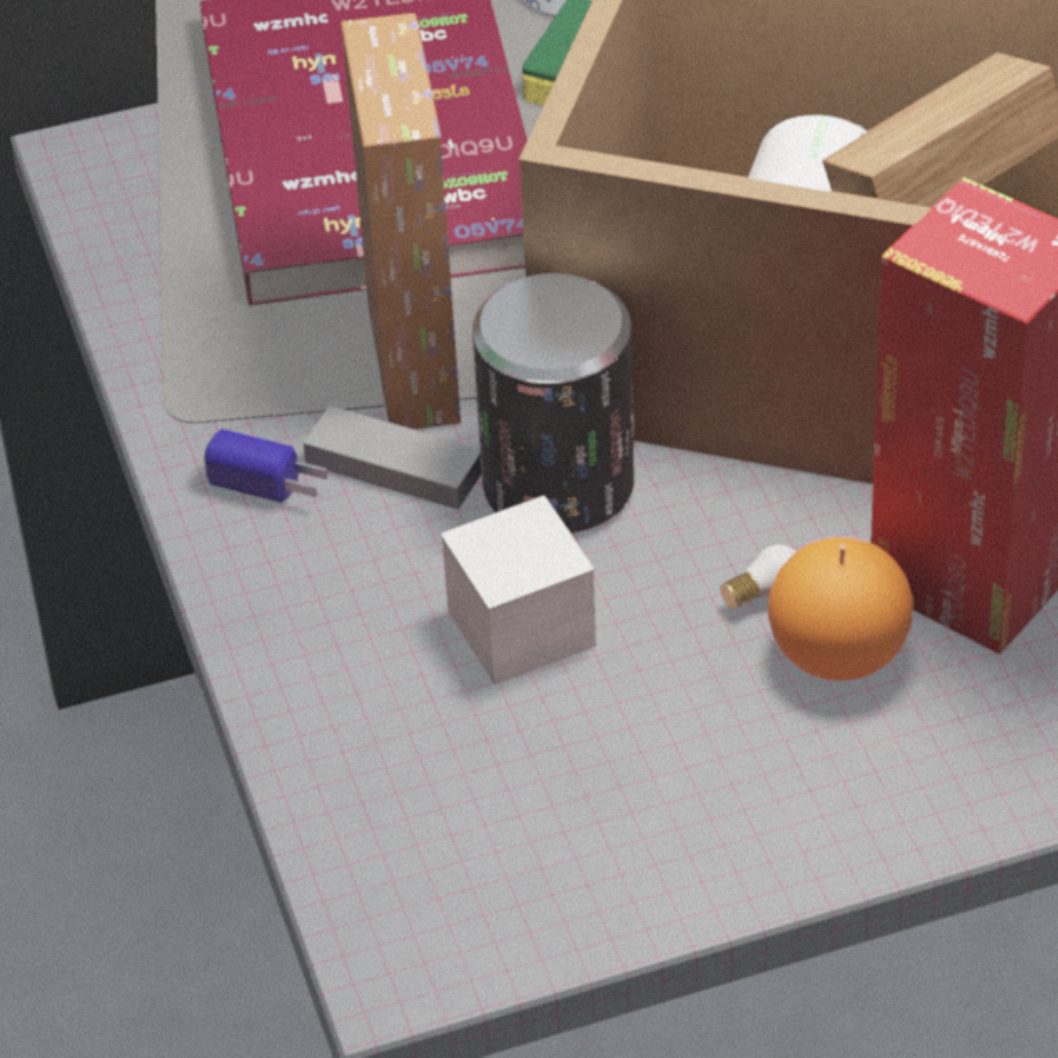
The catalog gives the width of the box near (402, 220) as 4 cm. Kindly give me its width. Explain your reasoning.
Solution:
Physical size = 4.0 cm (your figure)
So the width is 4.0 cm.
